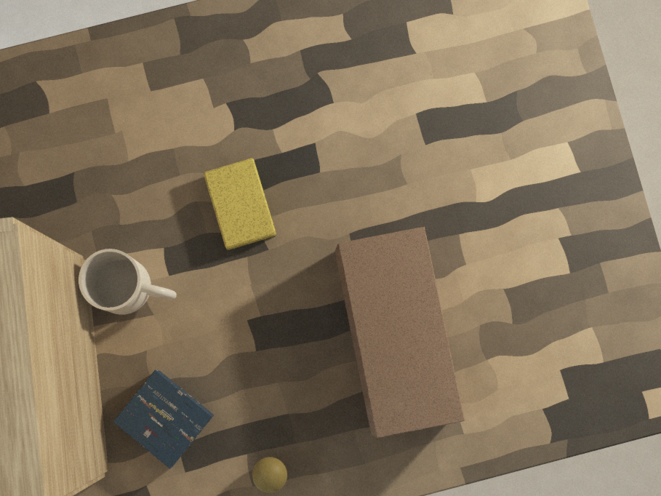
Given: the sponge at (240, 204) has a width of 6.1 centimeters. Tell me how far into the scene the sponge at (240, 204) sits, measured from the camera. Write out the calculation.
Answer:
Real size ≈ 6.1 cm (from the question)
Endpoints: (214, 211), (265, 196)
Size in pixels = √((265 − 214)² + (211 − 196)²) = 53 px
Focal length ≈ 990 px
Depth = focal length × real size / size in pixels = 990 × 6.1 / 53 = 113.9 cm
